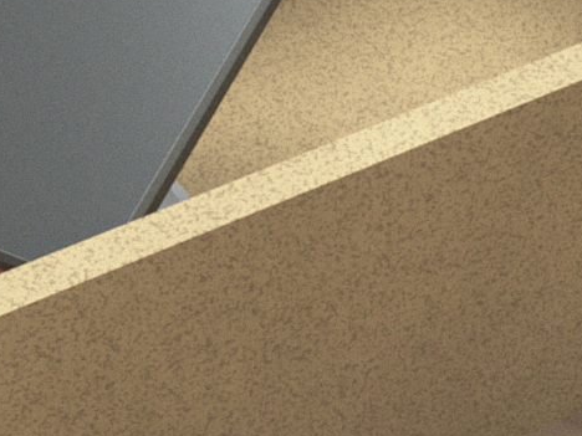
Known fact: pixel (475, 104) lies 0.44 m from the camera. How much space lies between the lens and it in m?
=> 0.44 m
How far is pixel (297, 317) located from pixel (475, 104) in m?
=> about 0.06 m
